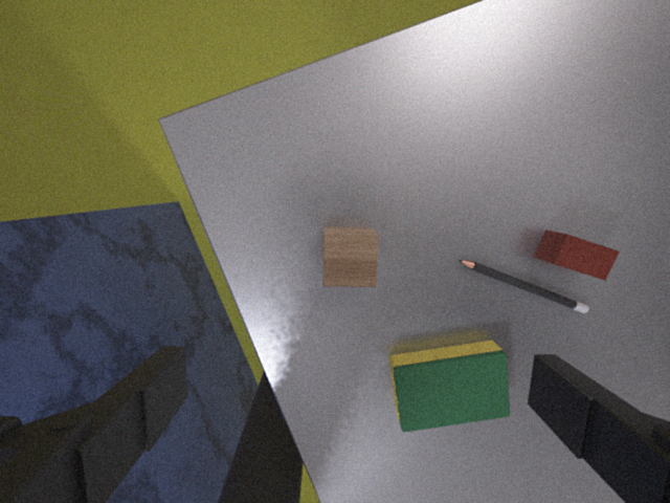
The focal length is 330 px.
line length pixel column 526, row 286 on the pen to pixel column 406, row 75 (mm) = 204
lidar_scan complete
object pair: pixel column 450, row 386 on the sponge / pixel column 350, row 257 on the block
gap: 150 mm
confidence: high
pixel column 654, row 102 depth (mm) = 274
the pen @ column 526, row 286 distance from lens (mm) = 295
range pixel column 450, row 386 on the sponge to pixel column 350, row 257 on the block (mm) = 150
